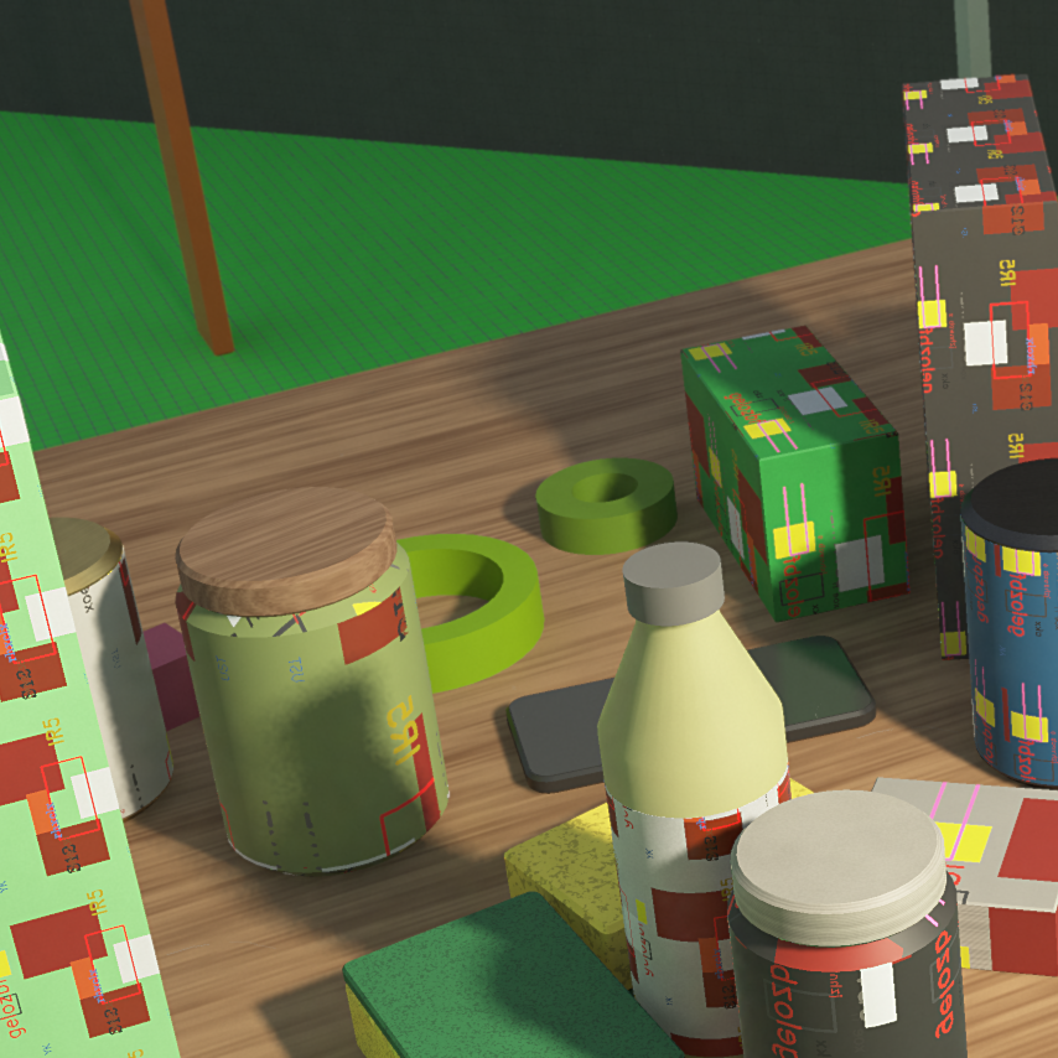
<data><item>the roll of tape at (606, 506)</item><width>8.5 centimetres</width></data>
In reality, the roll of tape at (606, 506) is 8.5 centimetres wide.
